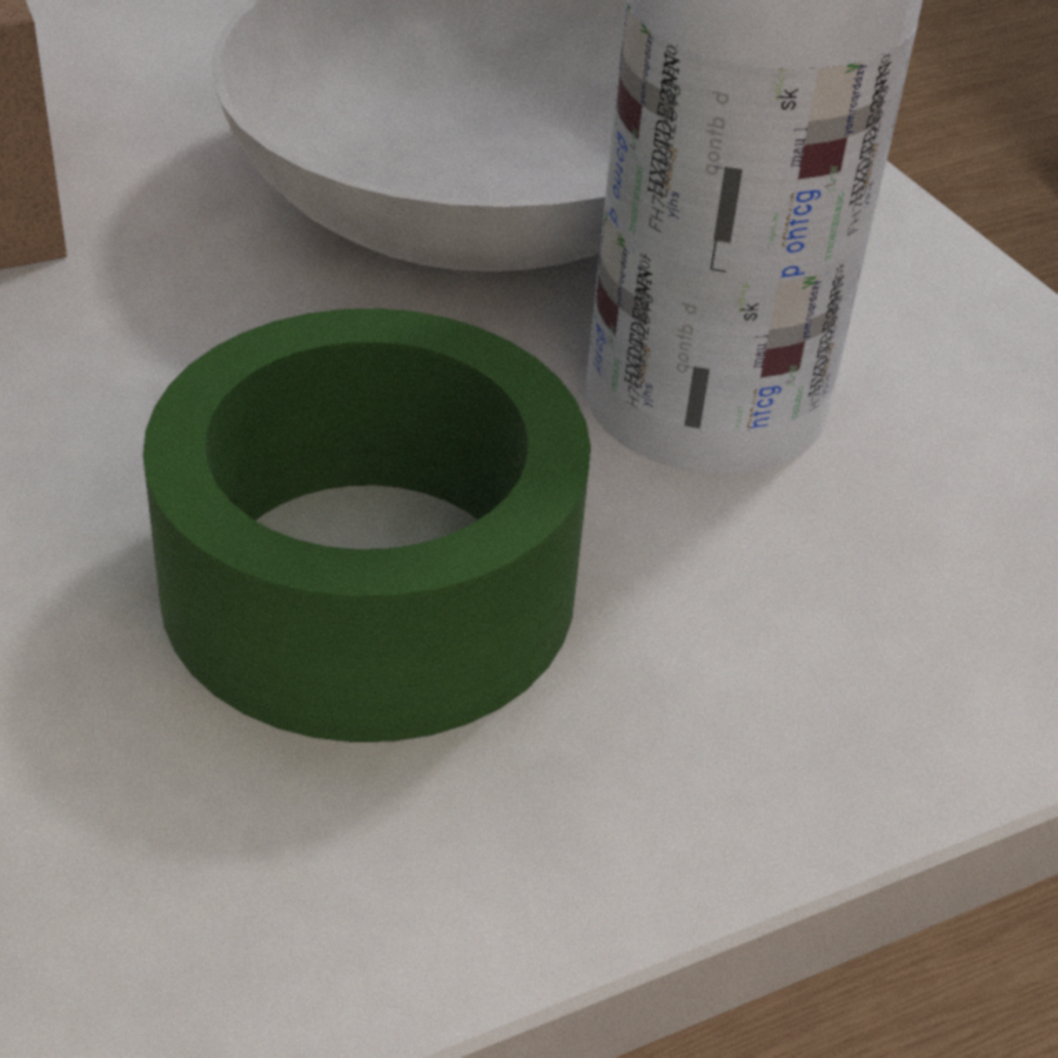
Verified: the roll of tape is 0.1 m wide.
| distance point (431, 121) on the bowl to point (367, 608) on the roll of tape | 0.28 m |
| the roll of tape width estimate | 0.1 m |
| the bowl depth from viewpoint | 0.61 m |
